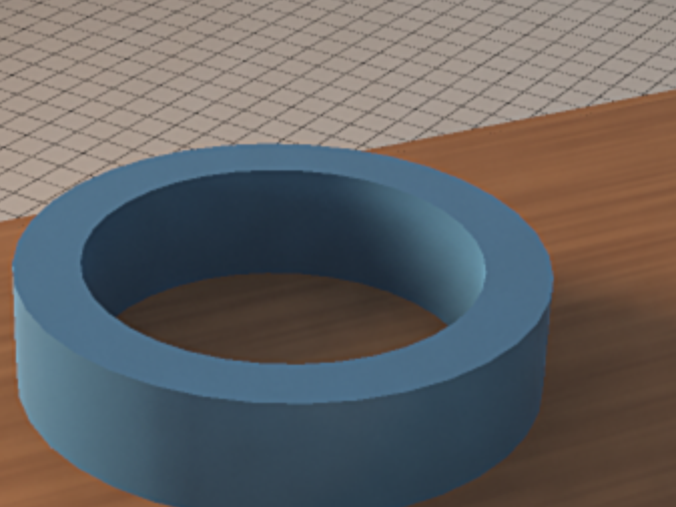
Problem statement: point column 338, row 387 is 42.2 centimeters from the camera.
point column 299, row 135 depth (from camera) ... 393.2 centimeters.
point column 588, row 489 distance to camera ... 44.4 centimeters.
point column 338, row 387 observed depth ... 42.2 centimeters.
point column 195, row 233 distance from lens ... 51 centimeters.
